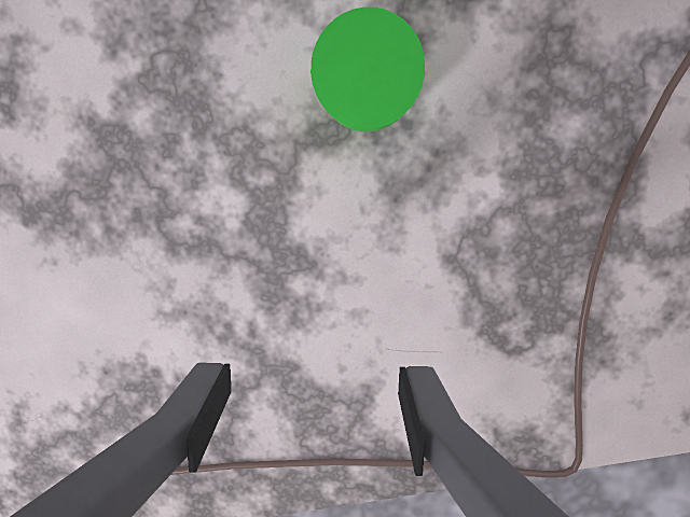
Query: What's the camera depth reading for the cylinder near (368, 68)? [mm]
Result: 154 mm
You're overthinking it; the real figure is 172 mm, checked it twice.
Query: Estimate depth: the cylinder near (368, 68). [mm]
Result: 172 mm
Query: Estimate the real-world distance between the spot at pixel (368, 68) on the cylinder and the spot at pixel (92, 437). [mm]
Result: 238 mm
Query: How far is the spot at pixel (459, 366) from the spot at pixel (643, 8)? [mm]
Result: 177 mm
